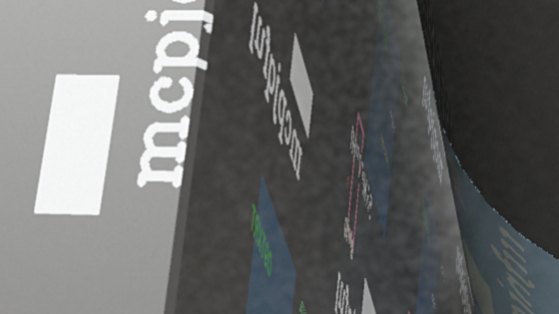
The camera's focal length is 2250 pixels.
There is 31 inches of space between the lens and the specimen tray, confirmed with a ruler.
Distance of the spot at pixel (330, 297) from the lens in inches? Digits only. 11.6
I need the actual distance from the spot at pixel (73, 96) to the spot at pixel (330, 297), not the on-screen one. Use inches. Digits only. 3.4
